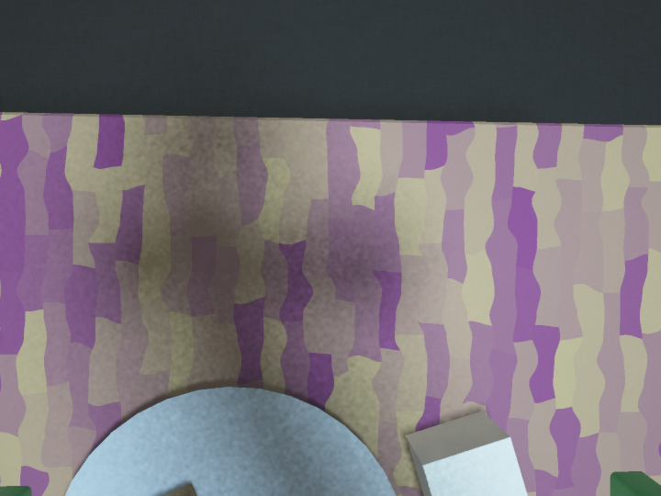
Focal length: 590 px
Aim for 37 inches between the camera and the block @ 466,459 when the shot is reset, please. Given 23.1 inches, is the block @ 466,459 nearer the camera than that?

Yes

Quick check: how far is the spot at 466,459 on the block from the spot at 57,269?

Approximately 10.5 inches

